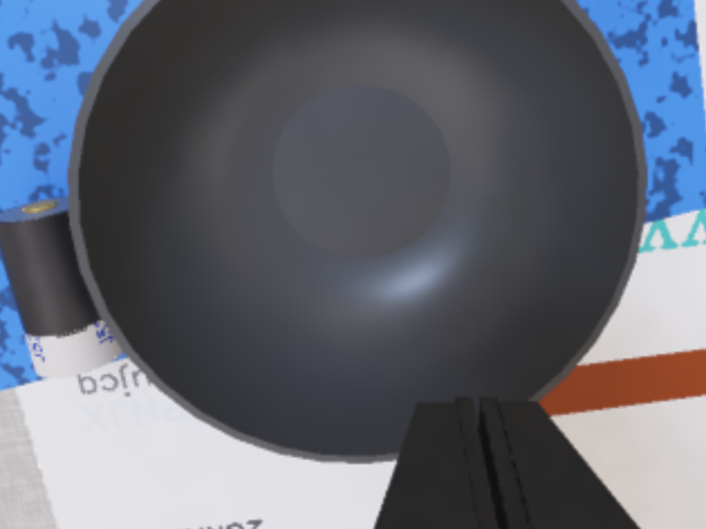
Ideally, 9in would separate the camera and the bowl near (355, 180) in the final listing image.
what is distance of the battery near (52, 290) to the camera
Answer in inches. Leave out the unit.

9

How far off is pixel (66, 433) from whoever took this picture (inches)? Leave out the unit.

11

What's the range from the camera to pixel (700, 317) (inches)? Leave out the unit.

11

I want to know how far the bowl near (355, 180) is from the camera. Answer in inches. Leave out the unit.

10

